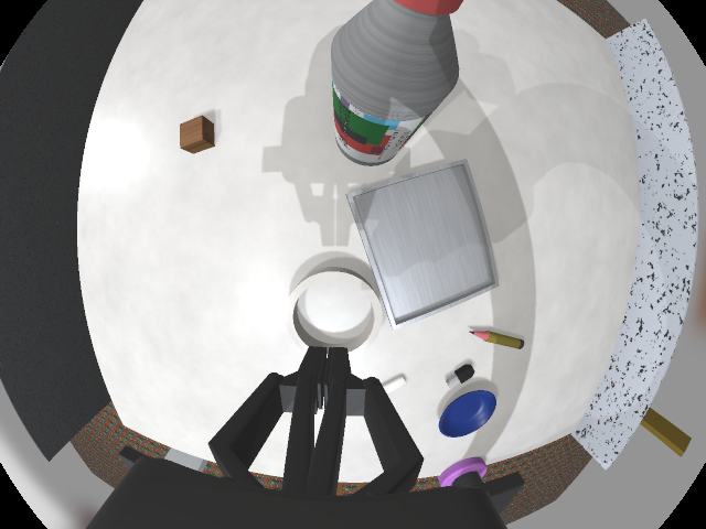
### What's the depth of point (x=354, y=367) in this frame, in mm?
264

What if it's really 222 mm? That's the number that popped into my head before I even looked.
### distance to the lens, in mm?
264

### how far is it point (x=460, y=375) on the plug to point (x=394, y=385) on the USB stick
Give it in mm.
81

